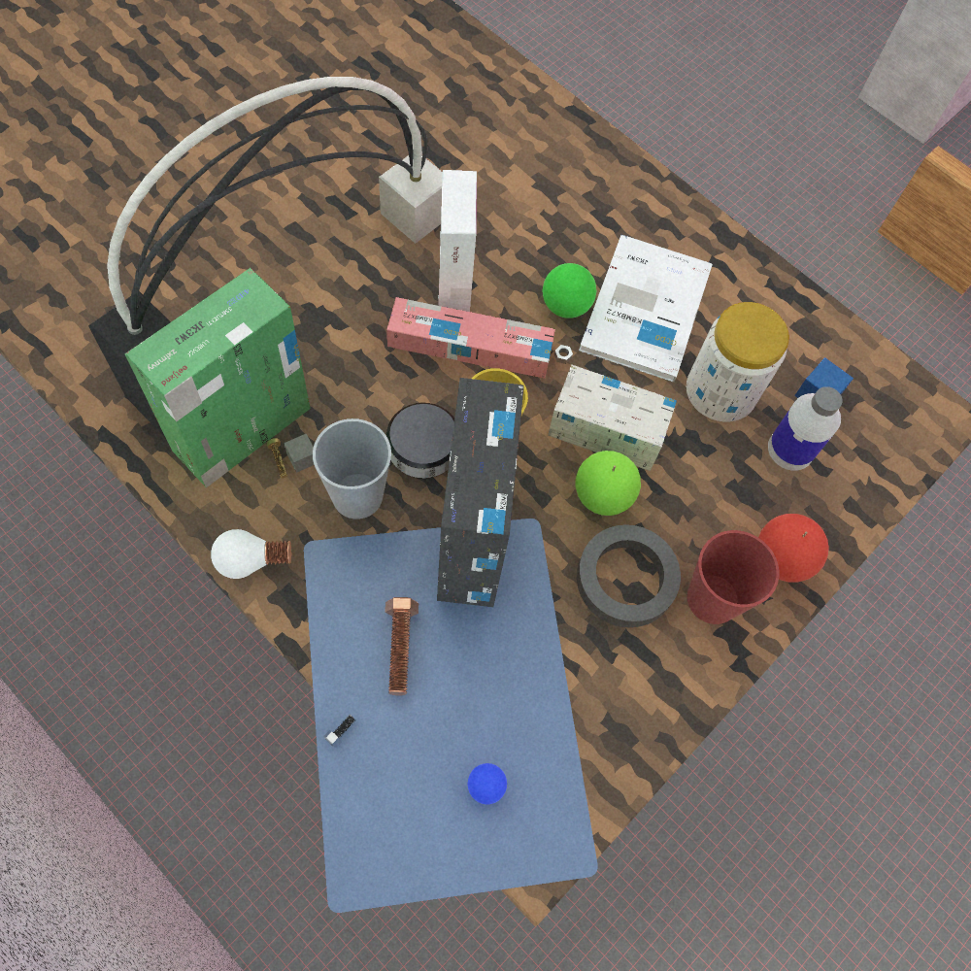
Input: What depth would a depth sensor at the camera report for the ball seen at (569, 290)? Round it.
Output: 124 cm
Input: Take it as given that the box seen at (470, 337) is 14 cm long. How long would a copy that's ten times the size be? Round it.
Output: 140 cm
